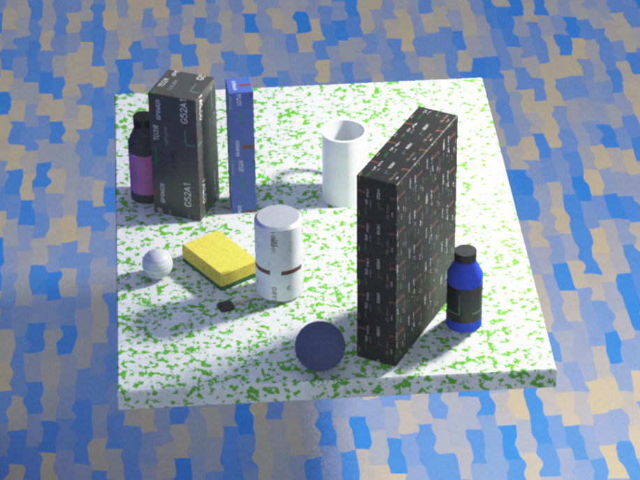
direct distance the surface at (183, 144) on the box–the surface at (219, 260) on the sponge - 0.19 meters.
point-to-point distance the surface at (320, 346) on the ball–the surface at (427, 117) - 0.33 meters.
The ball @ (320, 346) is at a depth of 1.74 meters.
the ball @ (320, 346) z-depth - 1.74 meters.
